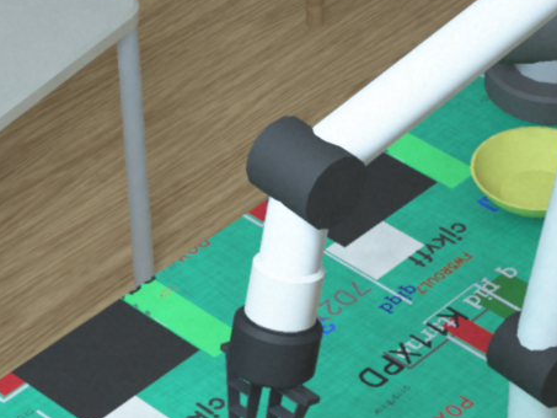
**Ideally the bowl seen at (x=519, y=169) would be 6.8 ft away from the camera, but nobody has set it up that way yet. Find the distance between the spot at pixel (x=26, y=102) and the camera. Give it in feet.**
9.9

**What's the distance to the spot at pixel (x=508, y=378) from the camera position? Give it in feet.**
6.7

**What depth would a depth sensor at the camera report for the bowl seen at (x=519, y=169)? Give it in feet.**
8.2

